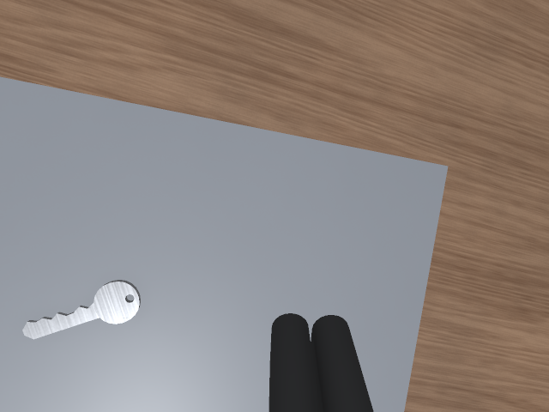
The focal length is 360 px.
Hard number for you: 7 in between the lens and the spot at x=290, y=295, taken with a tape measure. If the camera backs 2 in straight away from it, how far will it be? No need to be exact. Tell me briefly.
Going by the figure you gave, it's 9 in.

